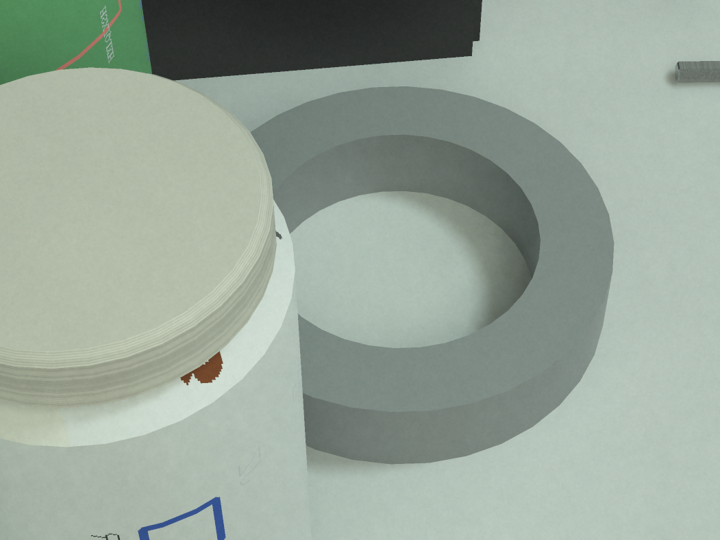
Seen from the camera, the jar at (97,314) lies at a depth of 0.259 m.
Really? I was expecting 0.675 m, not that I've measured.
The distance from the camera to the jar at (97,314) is 0.259 m.
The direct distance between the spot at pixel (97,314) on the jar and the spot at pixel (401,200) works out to 0.227 m.
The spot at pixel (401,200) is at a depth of 0.478 m.
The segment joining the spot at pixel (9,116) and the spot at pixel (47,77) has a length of 0.011 m.
